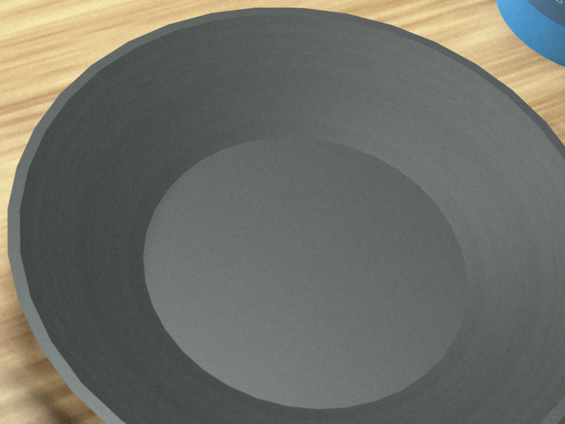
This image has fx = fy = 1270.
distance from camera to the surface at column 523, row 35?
Close to 41 centimetres.
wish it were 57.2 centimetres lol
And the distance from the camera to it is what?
The camera is 41 centimetres from the surface at column 523, row 35.
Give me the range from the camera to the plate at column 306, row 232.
34.8 centimetres, roughly.
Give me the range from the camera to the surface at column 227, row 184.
About 35.5 centimetres.
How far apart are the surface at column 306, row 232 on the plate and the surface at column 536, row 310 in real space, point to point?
Just about 6.6 centimetres.
